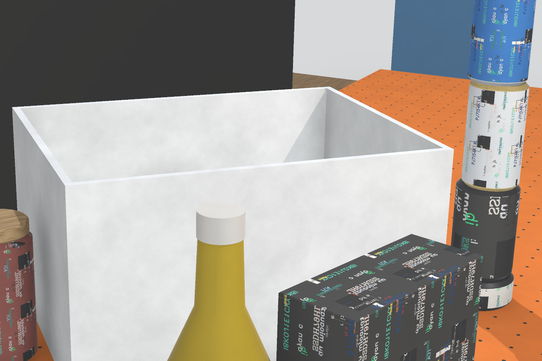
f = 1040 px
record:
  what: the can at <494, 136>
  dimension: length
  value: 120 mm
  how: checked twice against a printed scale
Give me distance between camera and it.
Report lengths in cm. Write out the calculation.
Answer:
True span ≈ 12.0 cm, as given
Edges: (490, 191), (499, 86)
Apparent span = √((499 - 490)² + (191 - 86)²) = 105 px
Distance = focal length × true span / apparent span = 1040 × 12.0 / 105 = 118.9 cm
